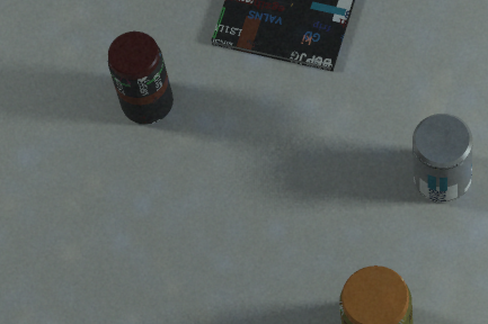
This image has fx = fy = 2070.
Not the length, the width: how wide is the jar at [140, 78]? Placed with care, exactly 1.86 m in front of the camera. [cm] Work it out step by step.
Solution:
Depth = 186.0 cm (from the question)
Endpoints: (113, 85), (165, 70)
Size in the image = sqrt((165 - 113)**2 + (85 - 70)**2) = 54 px
Actual size = depth * size in the image / focal length = 186.0 * 54 / 2070 = 4.9 cm
